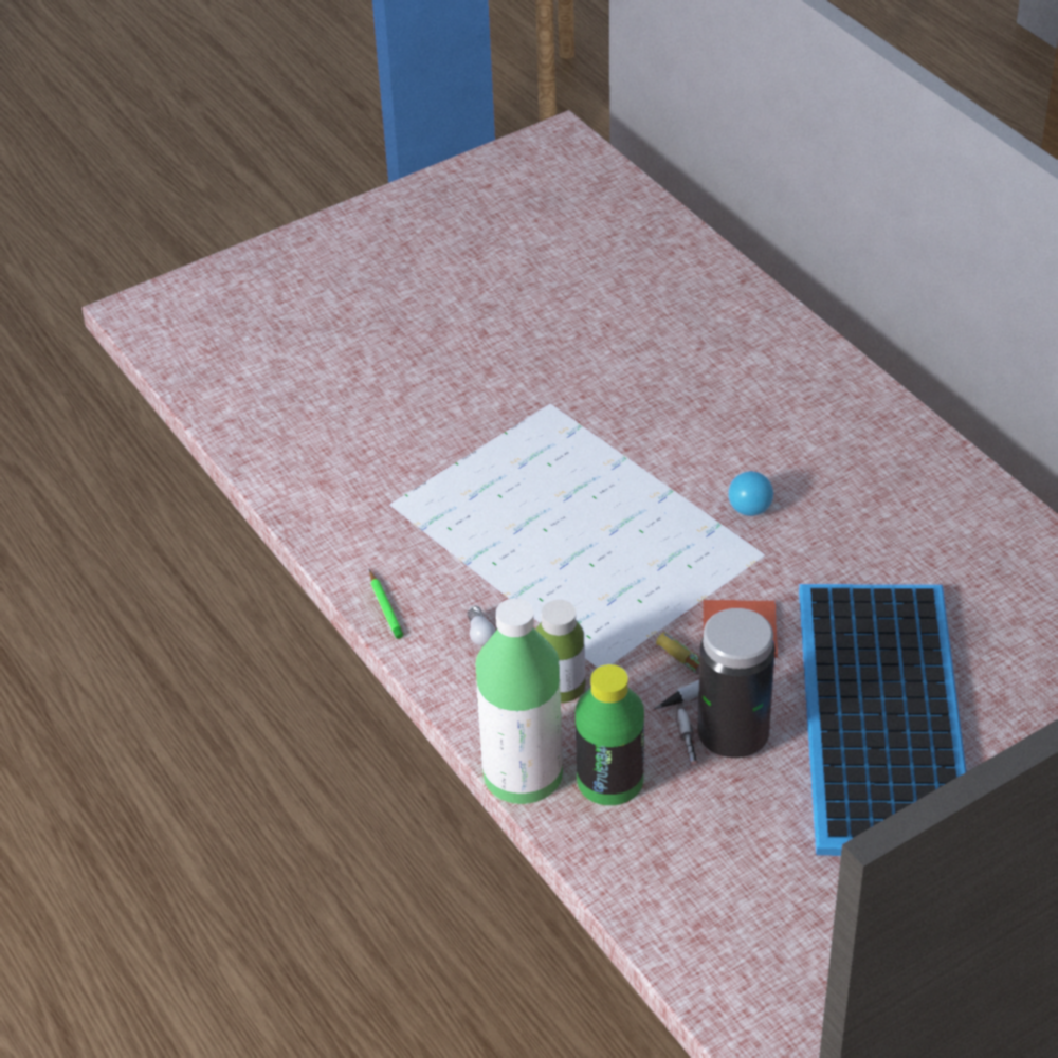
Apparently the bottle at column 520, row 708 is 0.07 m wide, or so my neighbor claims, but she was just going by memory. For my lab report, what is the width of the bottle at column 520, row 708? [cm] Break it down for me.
Depth ≈ 185.4 cm
Endpoints: (478, 703), (560, 699)
Apparent size = √((560 − 478)² + (703 − 699)²) = 82 px
Focal length ≈ 2270 px
Real size = depth × apparent size / focal length = 185.4 × 82 / 2270 = 6.7 cm
